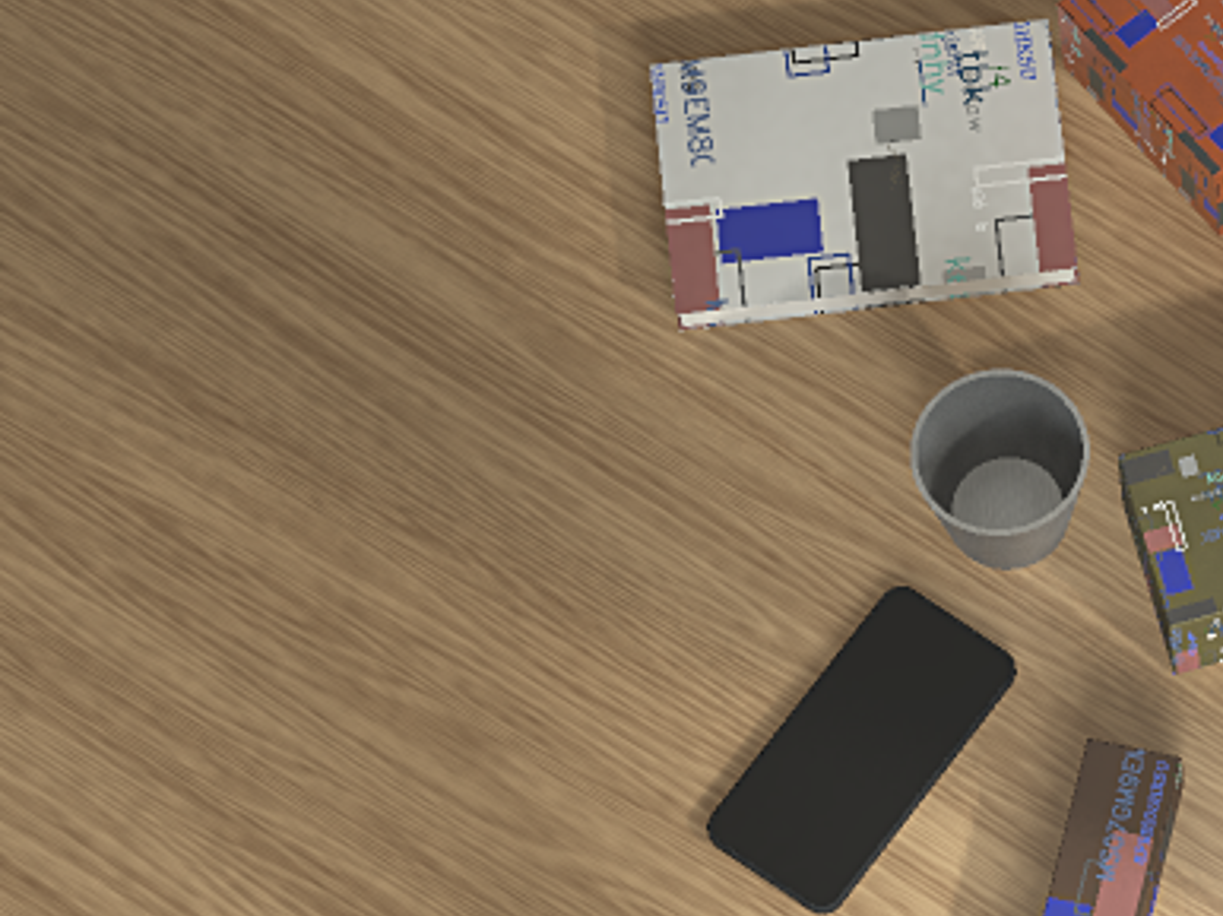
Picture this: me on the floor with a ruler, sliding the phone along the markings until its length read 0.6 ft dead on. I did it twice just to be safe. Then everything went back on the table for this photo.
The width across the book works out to 0.7 ft.
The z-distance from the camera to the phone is 17.7 ft.
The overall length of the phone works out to 0.6 ft.
